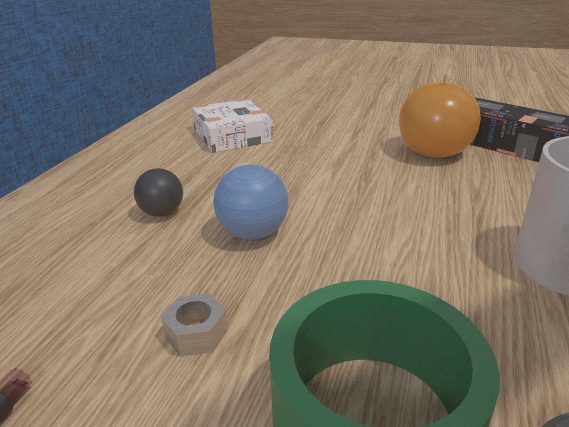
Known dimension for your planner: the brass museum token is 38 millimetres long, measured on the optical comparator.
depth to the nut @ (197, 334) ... 263 millimetres
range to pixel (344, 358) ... 263 millimetres
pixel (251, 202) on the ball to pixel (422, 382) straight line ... 159 millimetres
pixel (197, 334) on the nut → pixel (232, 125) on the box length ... 291 millimetres
